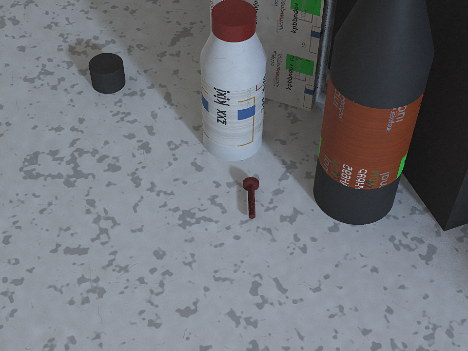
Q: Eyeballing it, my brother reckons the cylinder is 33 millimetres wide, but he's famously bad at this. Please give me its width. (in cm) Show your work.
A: Depth ≈ 60.2 cm
Endpoints: (90, 76), (124, 70)
Size in the image = √((124 − 90)² + (76 − 70)²) = 35 px
Focal length ≈ 730 px
Physical size = depth × size in the image / focal length = 60.2 × 35 / 730 = 2.9 cm
